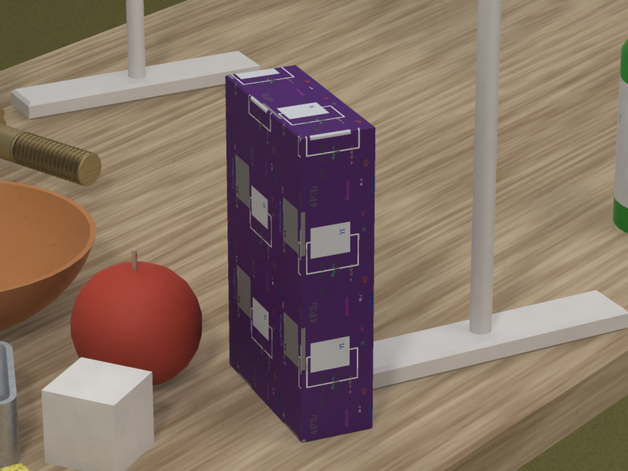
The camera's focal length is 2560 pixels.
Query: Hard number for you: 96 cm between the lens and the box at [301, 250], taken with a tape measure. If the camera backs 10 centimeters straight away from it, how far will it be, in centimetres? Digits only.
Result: 106
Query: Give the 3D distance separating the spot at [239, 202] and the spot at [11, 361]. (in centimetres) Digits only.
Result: 10.9
